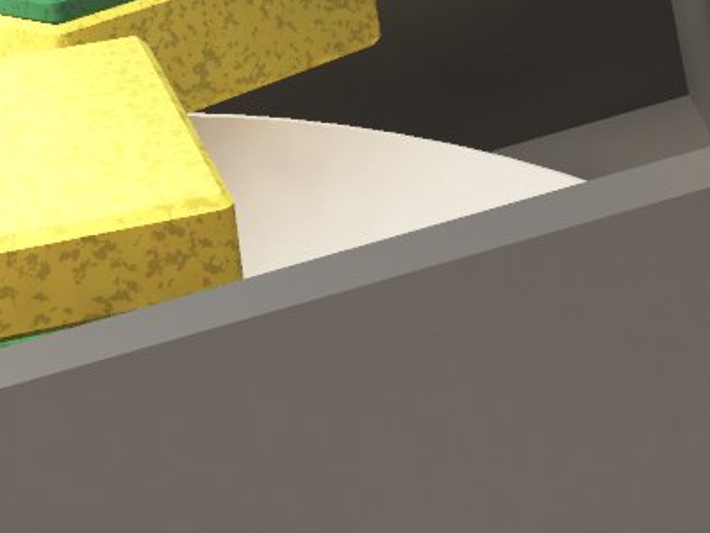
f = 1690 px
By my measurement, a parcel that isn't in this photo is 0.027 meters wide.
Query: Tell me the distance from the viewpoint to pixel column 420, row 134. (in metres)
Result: The scene depth at pixel column 420, row 134 is 0.527 meters.
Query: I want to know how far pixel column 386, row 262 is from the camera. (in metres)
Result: Along the camera's viewing axis, pixel column 386, row 262 is 0.203 meters out.
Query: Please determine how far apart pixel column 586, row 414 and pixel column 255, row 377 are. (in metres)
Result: The vector from pixel column 586, row 414 to pixel column 255, row 377 has a length of 0.043 meters.
